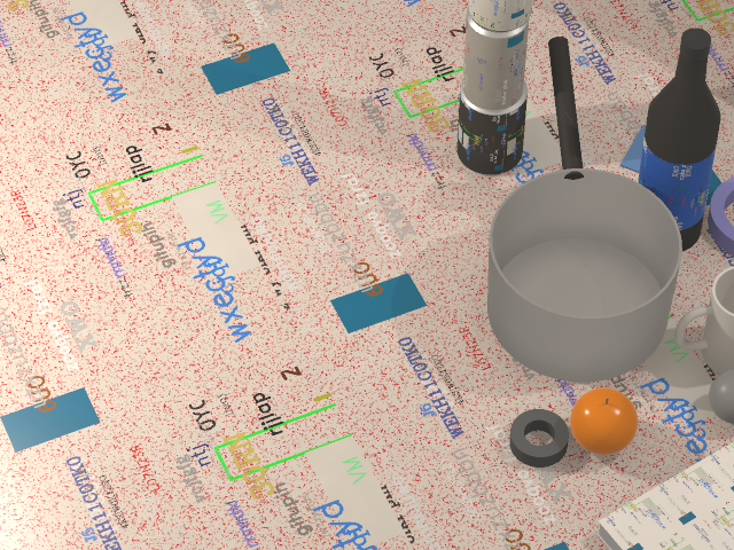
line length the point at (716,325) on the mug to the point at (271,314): 47 cm.
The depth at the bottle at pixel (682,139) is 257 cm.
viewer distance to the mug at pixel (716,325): 257 cm.
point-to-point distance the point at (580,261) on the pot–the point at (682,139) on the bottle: 21 cm.
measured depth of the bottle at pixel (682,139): 257 cm.
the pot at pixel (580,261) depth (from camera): 271 cm.
